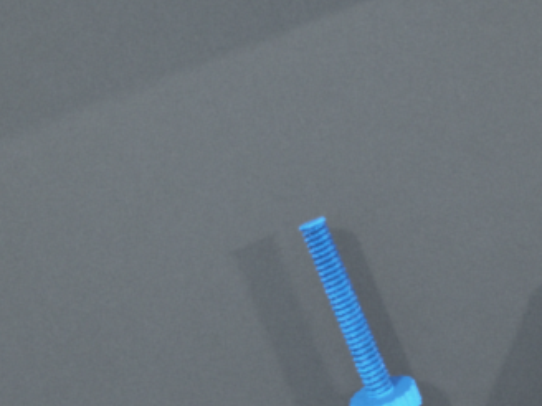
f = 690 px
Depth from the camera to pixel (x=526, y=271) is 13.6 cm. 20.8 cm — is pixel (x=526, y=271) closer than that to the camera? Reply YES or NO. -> YES
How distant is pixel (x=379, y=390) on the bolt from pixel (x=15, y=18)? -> 9.8 cm
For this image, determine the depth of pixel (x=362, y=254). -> 13.5 cm
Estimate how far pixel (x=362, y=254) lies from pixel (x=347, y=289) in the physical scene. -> 1.1 cm
